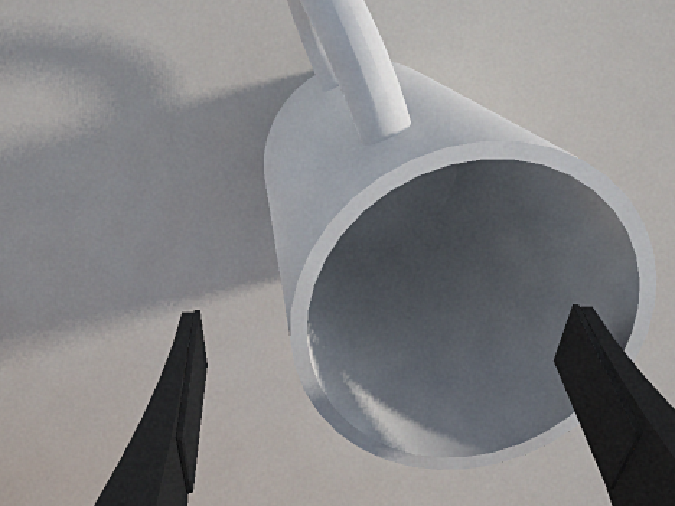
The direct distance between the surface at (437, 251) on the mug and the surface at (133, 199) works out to 9.9 cm.
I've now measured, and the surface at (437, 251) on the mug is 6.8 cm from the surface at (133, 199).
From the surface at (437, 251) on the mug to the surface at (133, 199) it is 6.8 cm.
